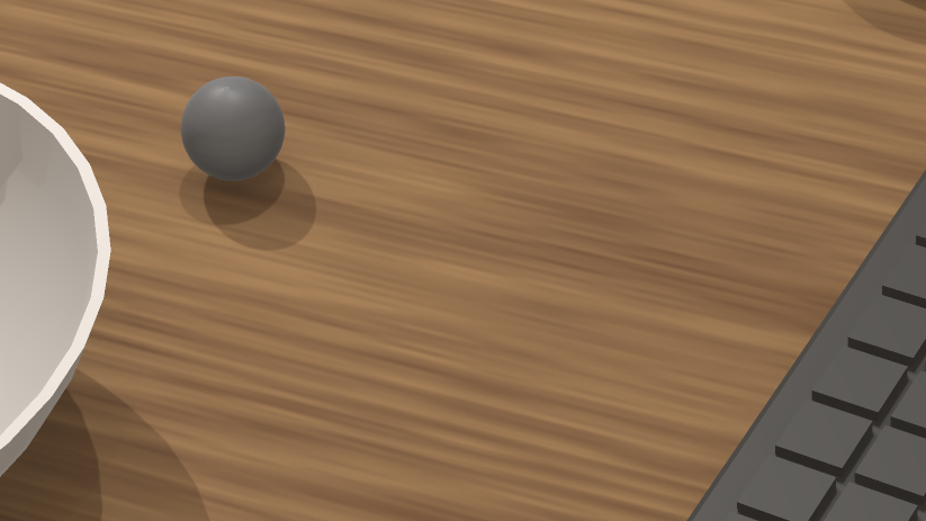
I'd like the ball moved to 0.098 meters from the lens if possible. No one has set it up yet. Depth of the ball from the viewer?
Roughly 0.782 meters
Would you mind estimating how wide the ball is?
Roughly 0.026 meters
